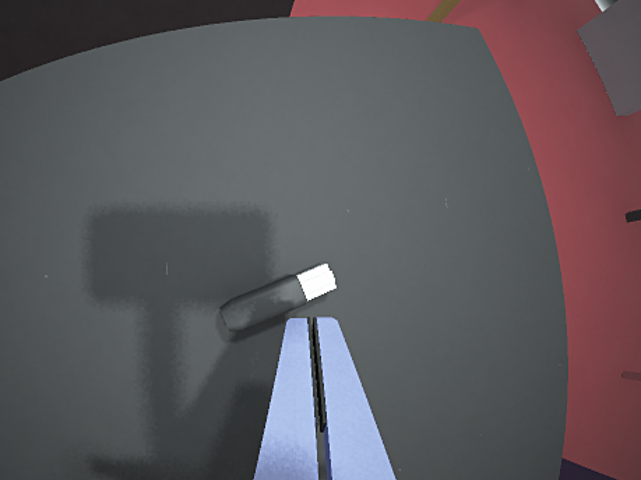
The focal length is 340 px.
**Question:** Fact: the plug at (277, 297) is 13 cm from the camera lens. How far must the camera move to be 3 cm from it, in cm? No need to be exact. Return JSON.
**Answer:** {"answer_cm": 10}

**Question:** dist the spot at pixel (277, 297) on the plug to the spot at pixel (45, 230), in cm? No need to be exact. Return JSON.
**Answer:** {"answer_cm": 11}

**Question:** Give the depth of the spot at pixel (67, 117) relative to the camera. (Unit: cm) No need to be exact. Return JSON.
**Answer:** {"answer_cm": 12}

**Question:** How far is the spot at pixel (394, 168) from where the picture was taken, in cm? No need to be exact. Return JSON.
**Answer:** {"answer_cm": 17}

